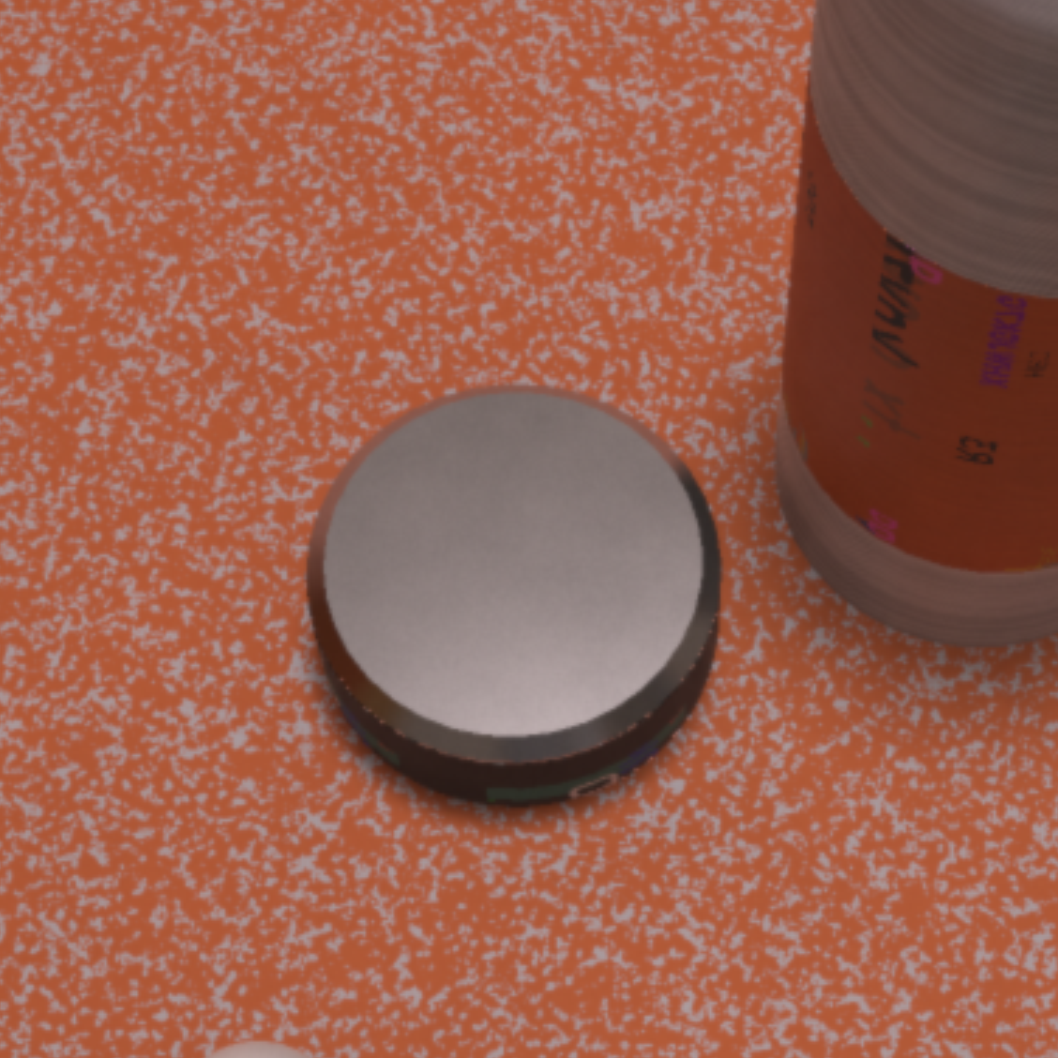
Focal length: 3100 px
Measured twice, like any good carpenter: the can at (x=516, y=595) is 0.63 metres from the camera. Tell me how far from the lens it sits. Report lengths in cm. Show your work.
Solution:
Depth = 63.0 cm (your figure)
There's nothing to calculate: the depth is 63.0 cm.
